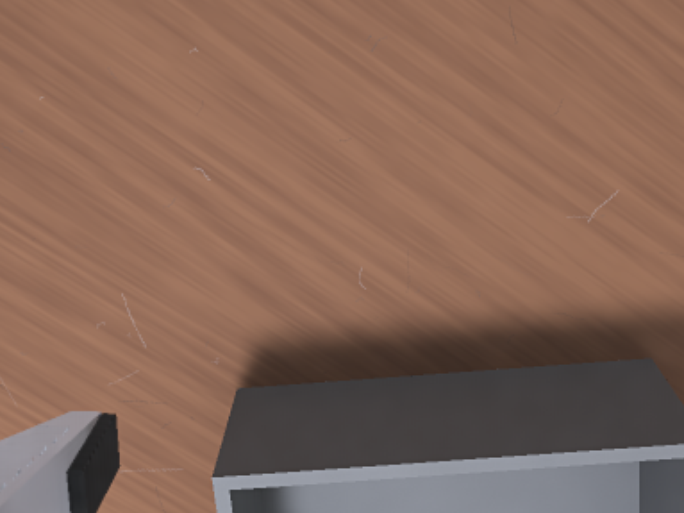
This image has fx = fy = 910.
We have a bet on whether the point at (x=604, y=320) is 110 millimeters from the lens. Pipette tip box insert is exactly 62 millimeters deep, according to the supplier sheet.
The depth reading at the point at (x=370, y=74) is 297 millimeters.
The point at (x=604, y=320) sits 324 millimeters from the camera.
